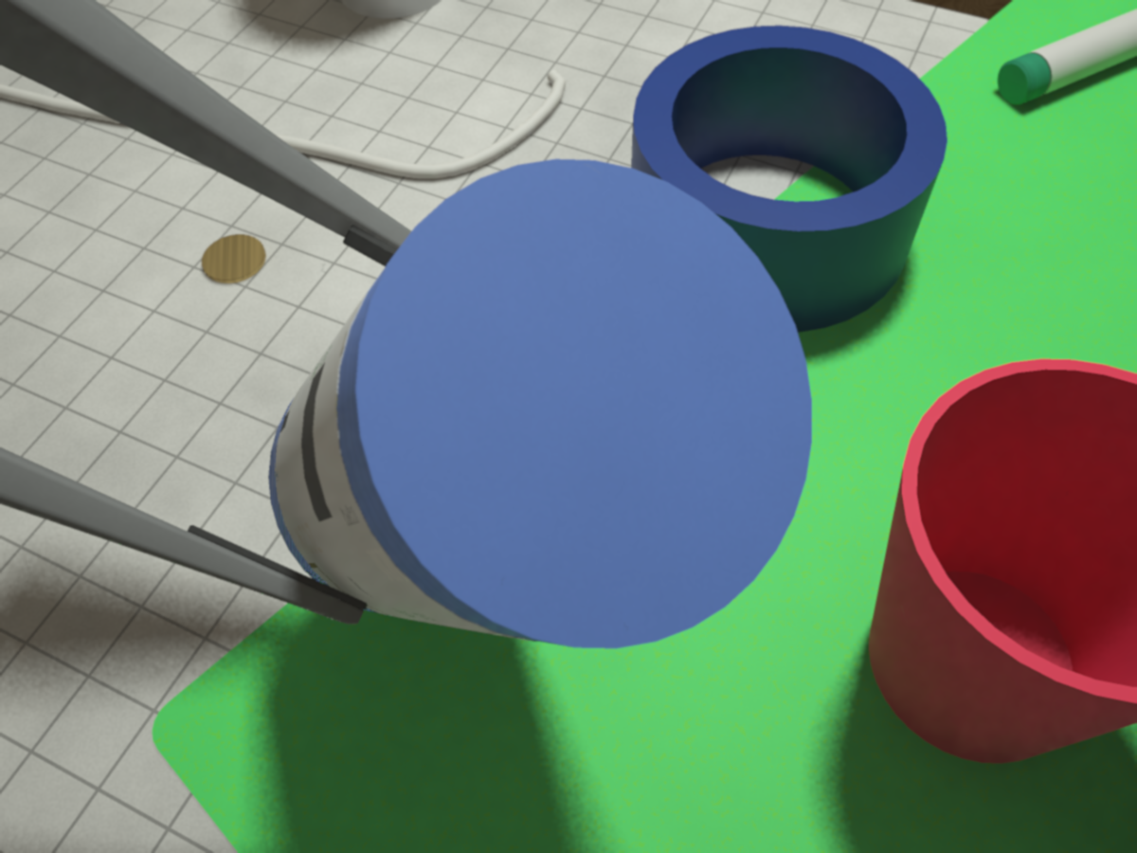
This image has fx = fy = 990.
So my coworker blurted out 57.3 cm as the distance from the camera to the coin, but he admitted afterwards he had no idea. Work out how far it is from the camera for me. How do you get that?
Actual size ≈ 2.3 cm
Edge pixels: (203, 269), (264, 248)
Size in pixels = √((264 − 203)² + (269 − 248)²) = 65 px
Distance from the camera = focal length × actual size / size in pixels = 990 × 2.3 / 65 = 35.0 cm
